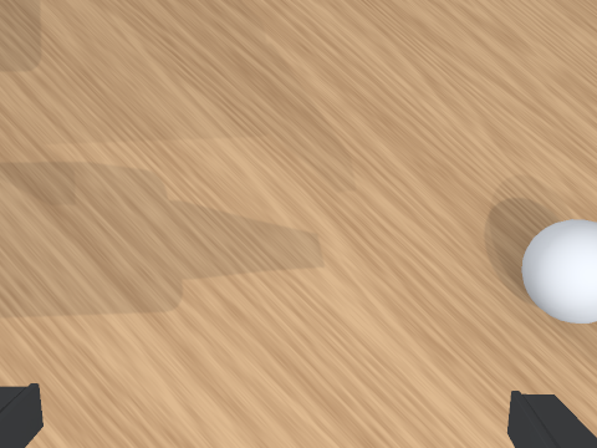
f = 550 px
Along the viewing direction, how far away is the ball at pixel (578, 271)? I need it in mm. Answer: Around 197 millimeters
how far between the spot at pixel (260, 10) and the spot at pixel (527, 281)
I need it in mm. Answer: Around 180 millimeters
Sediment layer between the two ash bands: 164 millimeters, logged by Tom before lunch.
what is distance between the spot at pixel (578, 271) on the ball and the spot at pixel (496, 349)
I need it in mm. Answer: Around 48 millimeters
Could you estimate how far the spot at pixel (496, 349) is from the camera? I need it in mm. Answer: Around 223 millimeters
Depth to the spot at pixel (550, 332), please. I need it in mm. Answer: Around 228 millimeters
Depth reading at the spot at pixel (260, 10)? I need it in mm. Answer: Around 276 millimeters
